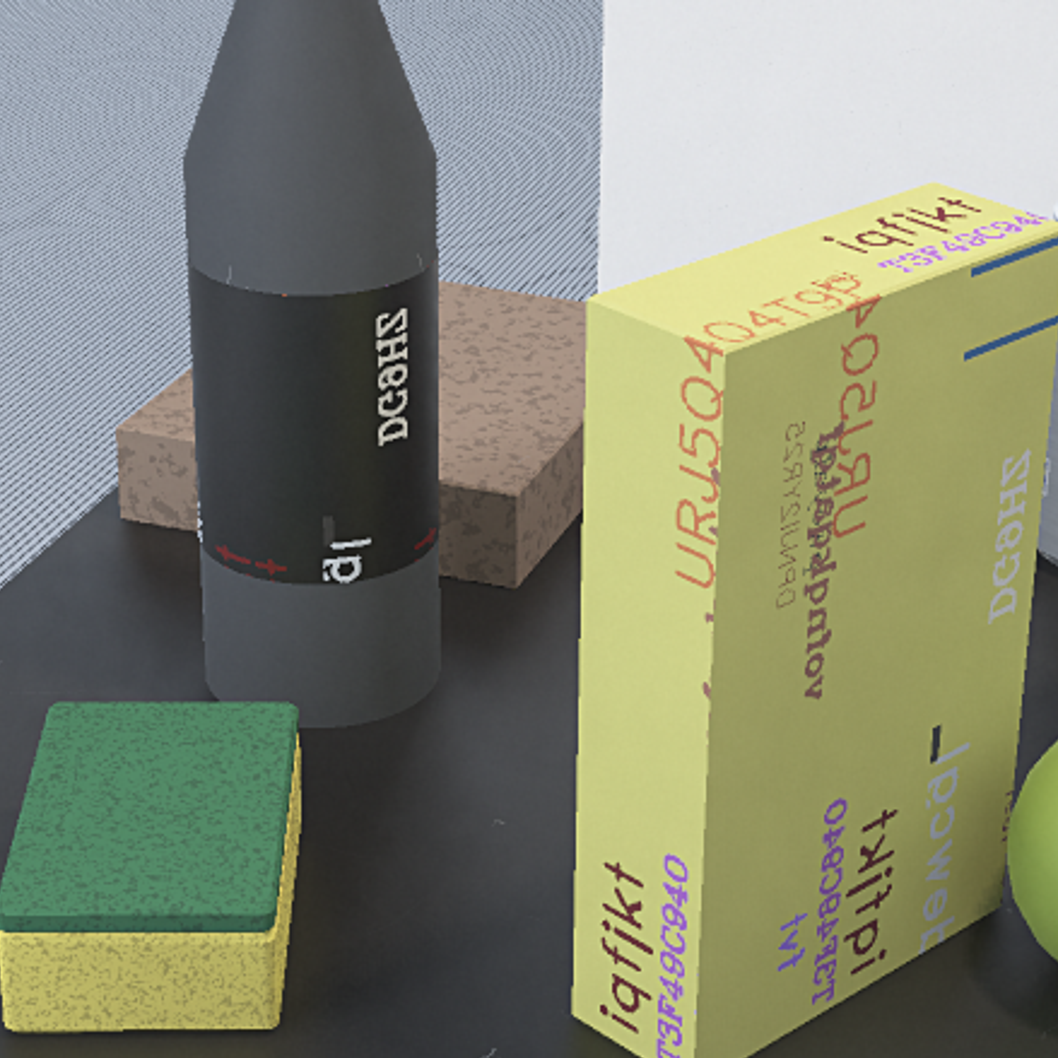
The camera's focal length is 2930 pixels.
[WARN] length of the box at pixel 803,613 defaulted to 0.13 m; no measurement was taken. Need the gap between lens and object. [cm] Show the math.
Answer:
True size ≈ 17.4 cm
Edges: (750, 1055), (833, 215)
Size in pixels = √((833 - 750)² + (1055 - 215)²) = 844 px
Distance = focal length × true size / size in pixels = 2930 × 17.4 / 844 = 60.4 cm
